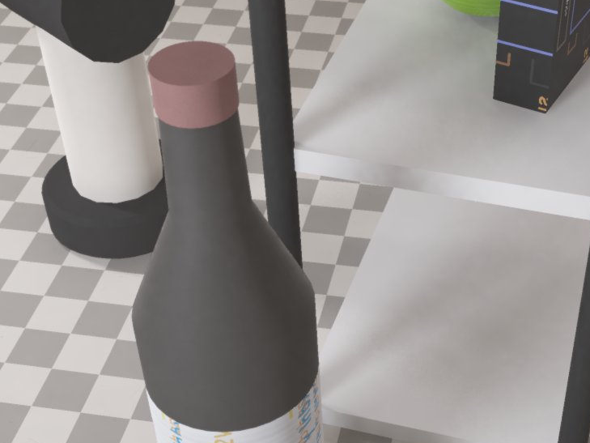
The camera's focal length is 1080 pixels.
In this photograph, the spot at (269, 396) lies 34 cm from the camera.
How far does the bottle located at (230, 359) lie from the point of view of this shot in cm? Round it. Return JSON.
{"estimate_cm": 33}
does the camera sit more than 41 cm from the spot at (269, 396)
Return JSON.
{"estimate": false}
